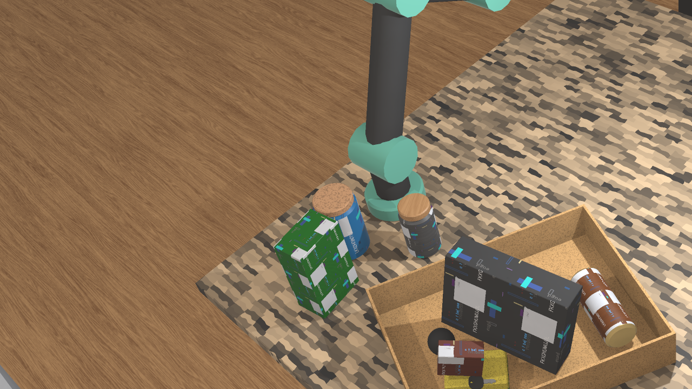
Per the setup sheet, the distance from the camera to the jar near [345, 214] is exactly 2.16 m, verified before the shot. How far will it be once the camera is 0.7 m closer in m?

1.46 m.

